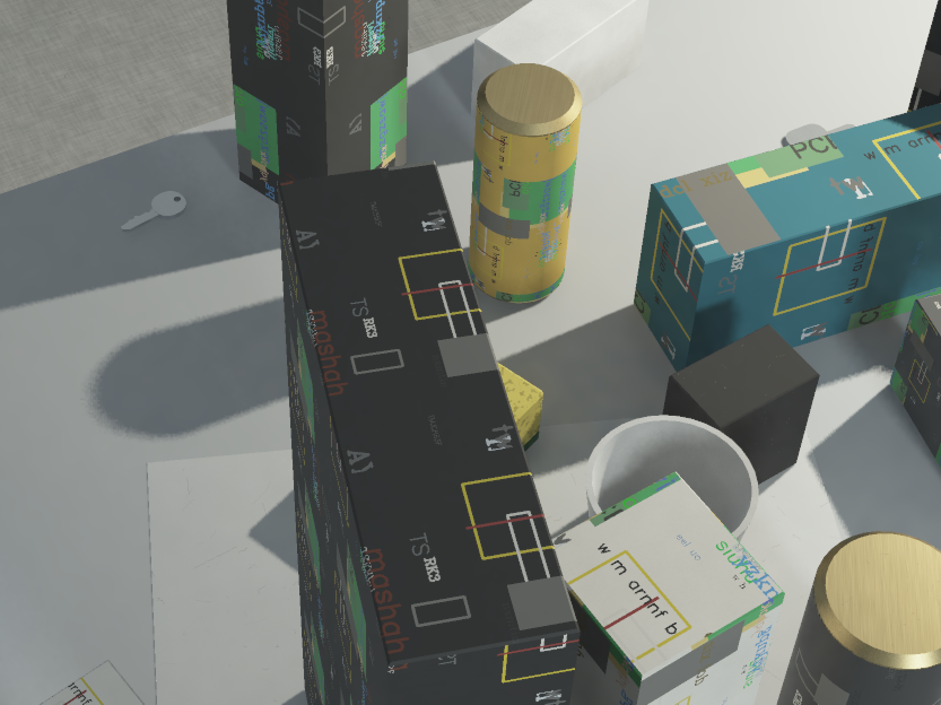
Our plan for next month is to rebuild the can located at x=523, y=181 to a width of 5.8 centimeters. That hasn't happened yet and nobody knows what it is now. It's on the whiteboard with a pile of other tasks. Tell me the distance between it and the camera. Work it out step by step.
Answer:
Real size ~ 5.2 cm
Edges: (472, 180), (572, 185)
Size in pixels = sqrt((572 - 472)**2 + (185 - 180)**2) = 100 px
Focal length ~ 1940 px
Distance = focal length * real size / size in pixels = 1940 * 5.2 / 100 = 100.9 cm
